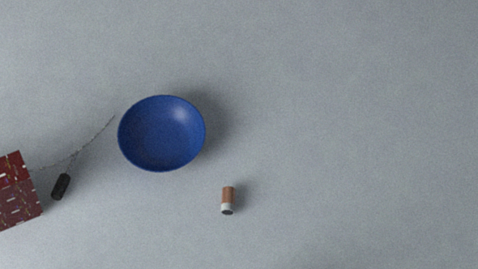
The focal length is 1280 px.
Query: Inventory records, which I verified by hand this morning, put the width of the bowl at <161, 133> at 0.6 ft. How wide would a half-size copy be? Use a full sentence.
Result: It works out to 0.3 ft.
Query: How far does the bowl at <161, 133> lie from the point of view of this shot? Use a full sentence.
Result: The bowl at <161, 133> has a depth from the camera of 8.9 ft.
